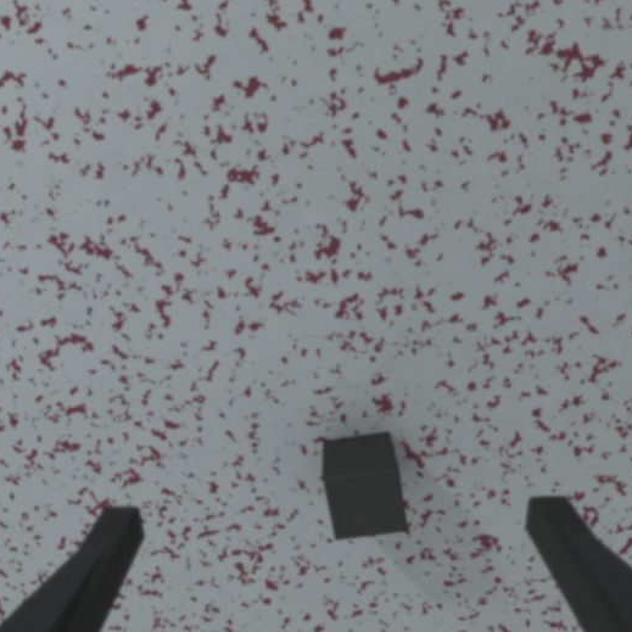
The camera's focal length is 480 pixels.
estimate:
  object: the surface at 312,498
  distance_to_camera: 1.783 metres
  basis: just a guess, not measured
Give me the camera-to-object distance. approx. 0.183 metres
